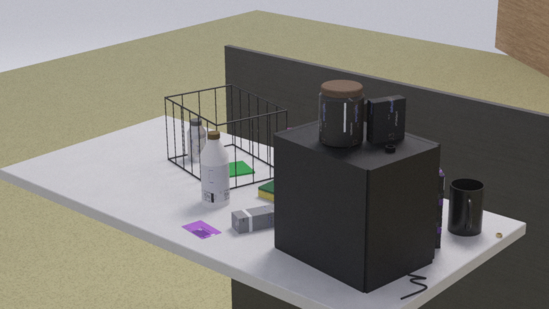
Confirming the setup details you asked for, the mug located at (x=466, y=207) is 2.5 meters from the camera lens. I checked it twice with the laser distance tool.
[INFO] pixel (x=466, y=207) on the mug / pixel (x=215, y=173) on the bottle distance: 0.7 meters
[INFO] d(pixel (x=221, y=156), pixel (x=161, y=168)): 0.4 meters
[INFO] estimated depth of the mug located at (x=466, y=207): 2.5 meters
